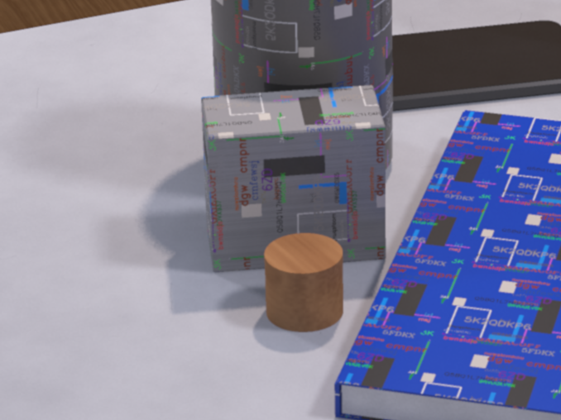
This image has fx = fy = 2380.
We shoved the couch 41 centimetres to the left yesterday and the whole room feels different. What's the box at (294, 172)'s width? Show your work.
Distance ≈ 103.2 cm
Opposite edges: (205, 184), (385, 172)
Size in the image = √((385 - 205)² + (184 - 172)²) = 180 px
Real size = distance · size in the image / focal length = 103.2 · 180 / 2380 = 7.8 cm
